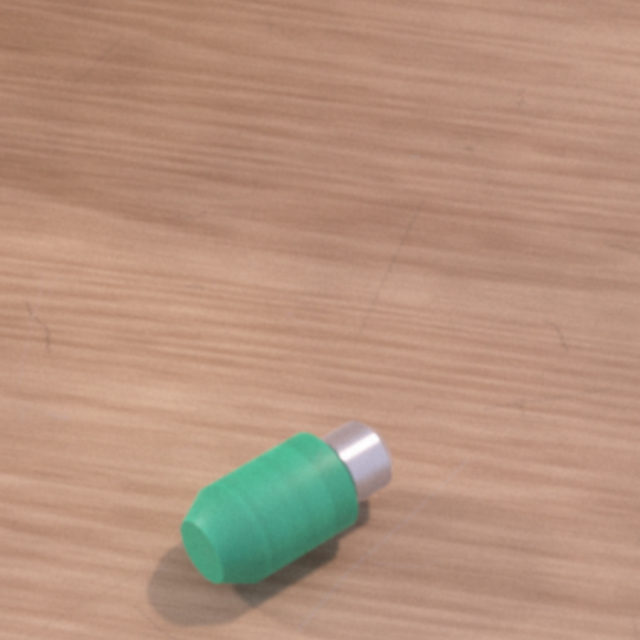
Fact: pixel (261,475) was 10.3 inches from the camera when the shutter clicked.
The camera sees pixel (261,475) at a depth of 10.3 inches.
